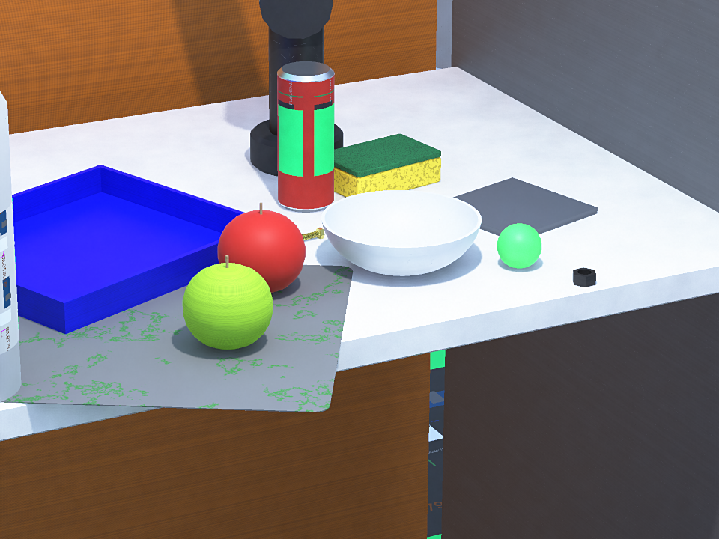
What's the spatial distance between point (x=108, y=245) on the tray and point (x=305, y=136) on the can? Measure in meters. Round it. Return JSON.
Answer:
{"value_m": 0.2}
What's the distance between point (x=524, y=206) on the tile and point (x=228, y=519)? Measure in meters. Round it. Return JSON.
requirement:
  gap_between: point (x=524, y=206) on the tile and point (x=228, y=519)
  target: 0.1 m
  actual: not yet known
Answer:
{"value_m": 0.8}
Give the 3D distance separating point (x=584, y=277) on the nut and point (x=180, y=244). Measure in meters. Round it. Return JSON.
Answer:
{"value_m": 0.4}
